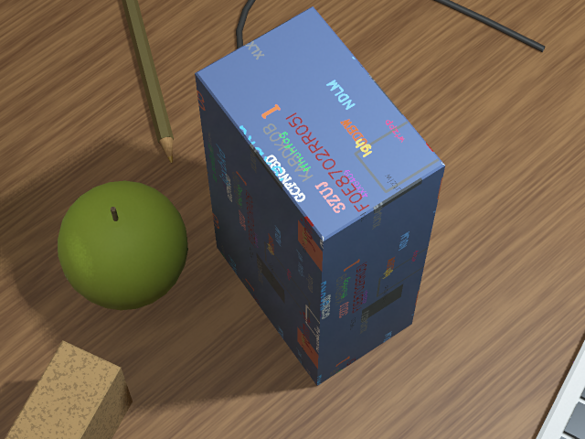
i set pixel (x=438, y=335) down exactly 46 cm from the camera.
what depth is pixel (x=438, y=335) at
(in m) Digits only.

0.46

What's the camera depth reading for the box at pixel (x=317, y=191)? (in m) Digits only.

0.354

